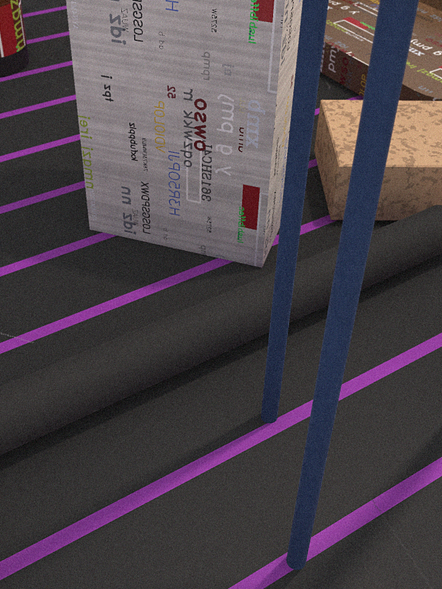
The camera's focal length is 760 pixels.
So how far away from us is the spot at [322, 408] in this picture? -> 0.21 m or so.
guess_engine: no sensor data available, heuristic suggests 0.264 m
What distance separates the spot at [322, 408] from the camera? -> Around 0.21 m.
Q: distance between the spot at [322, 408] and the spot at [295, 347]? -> approx 0.14 m
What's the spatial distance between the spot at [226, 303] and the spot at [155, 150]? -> Straight line: 0.088 m.
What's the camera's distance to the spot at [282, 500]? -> I'd estimate 0.289 m.
